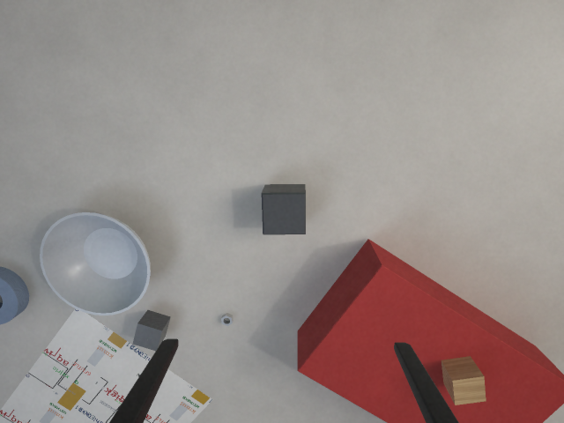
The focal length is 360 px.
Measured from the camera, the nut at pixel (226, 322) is 44.2 cm away.
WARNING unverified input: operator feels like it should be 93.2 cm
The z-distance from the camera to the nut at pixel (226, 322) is 44.2 cm.
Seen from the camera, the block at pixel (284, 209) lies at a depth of 35.8 cm.
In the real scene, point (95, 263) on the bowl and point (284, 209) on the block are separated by 24 cm, point to point.
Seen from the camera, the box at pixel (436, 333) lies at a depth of 35.6 cm.
